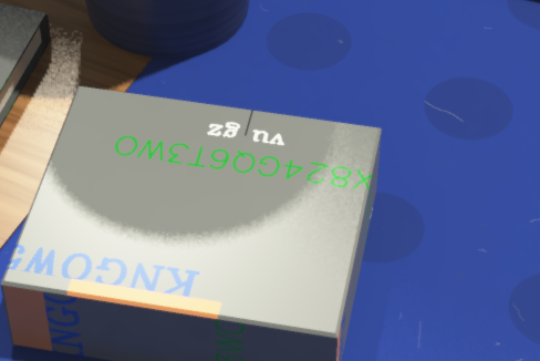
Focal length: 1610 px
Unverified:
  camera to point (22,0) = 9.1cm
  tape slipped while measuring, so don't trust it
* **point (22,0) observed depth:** 50.7cm.
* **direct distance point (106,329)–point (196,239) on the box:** 3.2cm.
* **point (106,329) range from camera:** 40.2cm.
